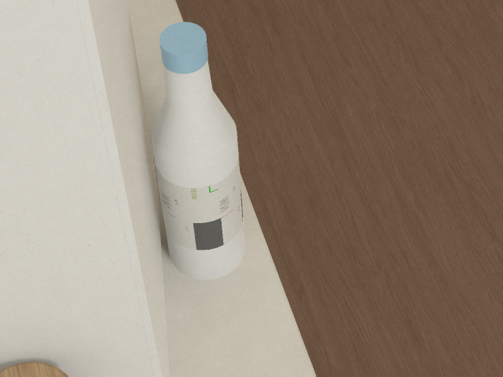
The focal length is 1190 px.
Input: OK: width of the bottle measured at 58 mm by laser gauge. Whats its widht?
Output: 58 mm
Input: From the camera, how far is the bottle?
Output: around 807 mm
